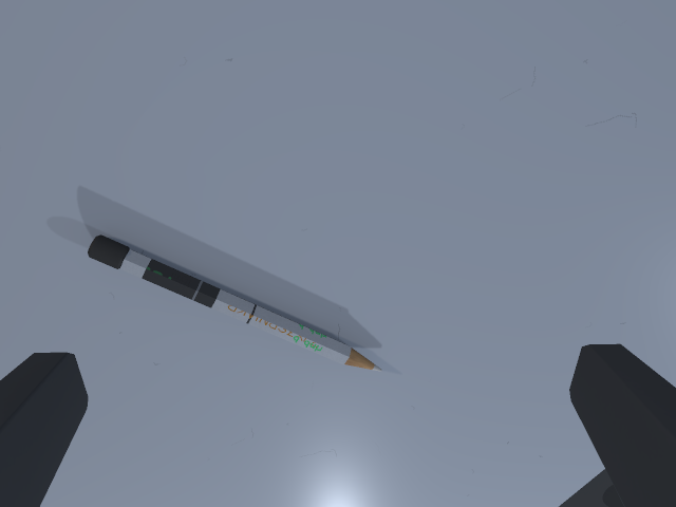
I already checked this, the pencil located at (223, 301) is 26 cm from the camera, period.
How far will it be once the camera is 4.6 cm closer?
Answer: 21.4 cm.
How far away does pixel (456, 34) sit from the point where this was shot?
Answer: 21.8 cm.
